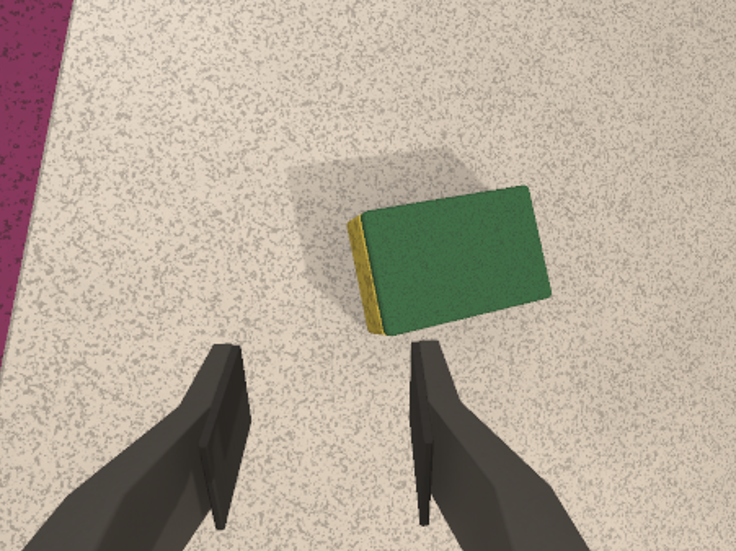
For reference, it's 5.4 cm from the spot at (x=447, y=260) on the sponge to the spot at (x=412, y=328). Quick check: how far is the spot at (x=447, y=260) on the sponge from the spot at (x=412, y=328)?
5.4 cm

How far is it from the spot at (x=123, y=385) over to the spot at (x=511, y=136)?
34.9 cm

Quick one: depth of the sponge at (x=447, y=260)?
38.1 cm

